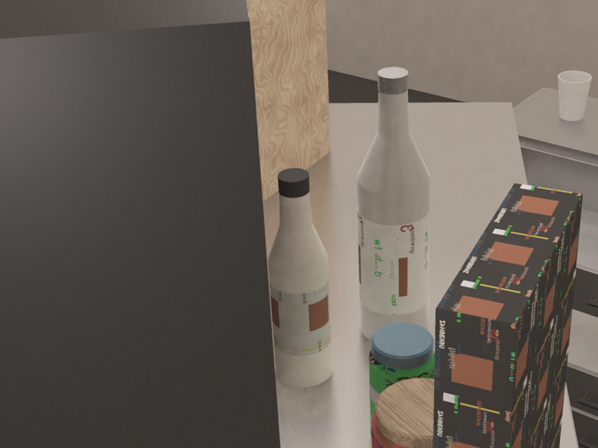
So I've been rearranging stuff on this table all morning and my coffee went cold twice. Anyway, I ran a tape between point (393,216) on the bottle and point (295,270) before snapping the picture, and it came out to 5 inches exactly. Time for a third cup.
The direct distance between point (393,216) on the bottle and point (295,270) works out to 5 inches.
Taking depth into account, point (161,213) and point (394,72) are 18 inches apart.
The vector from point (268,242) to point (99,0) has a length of 30 inches.
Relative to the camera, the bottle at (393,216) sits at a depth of 45 inches.
